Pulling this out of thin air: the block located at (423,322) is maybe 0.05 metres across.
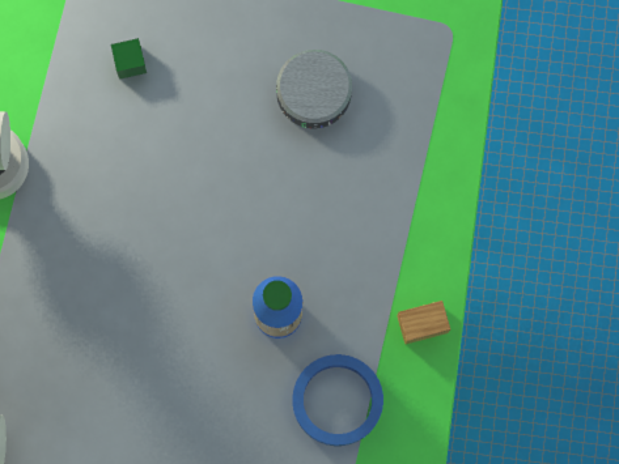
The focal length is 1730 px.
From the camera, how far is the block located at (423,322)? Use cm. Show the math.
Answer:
Real size ≈ 3.6 cm
Endpoints: (419, 306), (427, 338)
Size in pixels = √((427 − 419)² + (338 − 306)²) = 33 px
Depth = focal length × real size ÷ size in pixels = 1730 × 3.6 ÷ 33 = 188.7 cm
